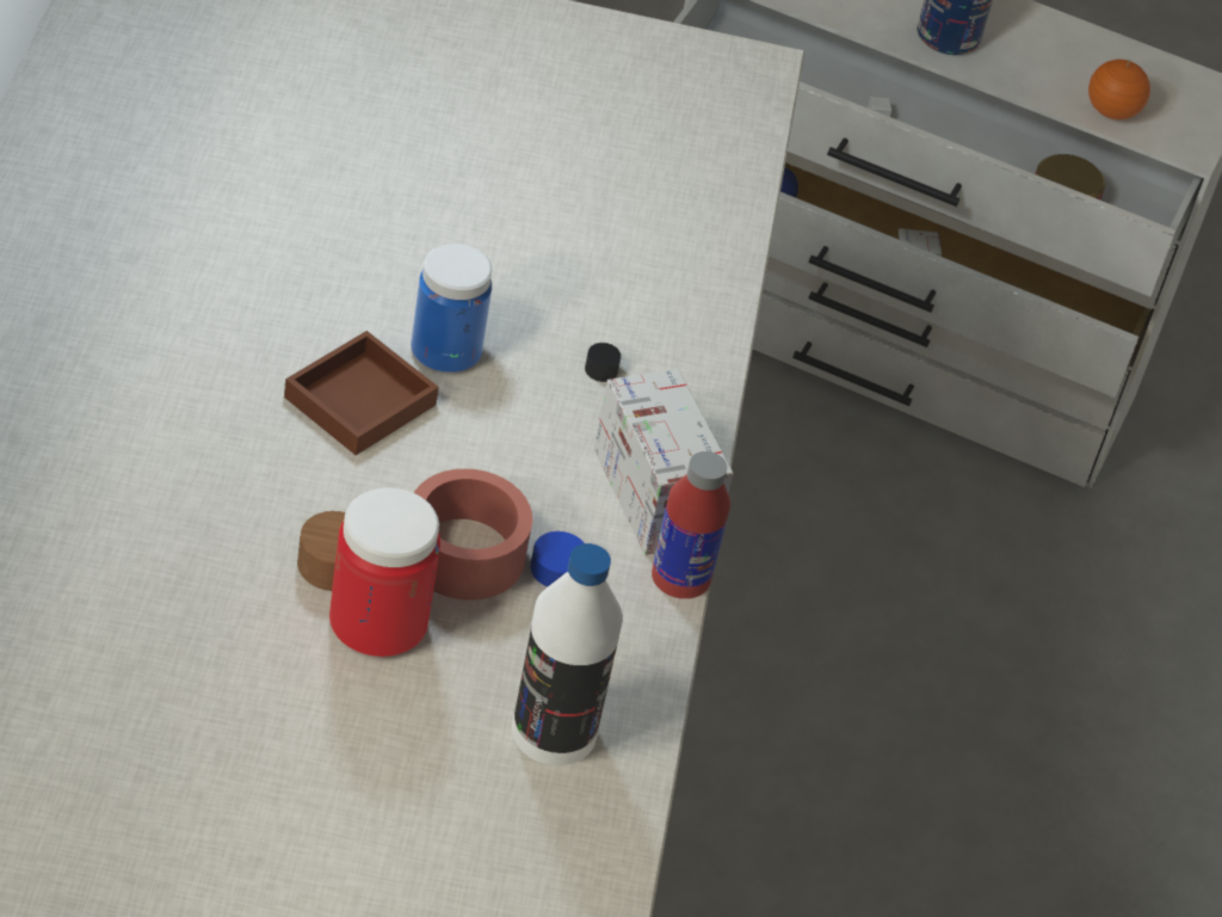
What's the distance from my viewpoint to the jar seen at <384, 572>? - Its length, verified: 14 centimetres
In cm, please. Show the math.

True size = 14.0 cm (your figure)
Edges: (373, 654), (396, 488)
Size in the image = sqrt((396 - 373)^2 + (654 - 488)^2) = 168 px
Focal length: about 2930 px
Depth = focal length * true size / size in the image = 2930 * 14.0 / 168 = 244.2 cm
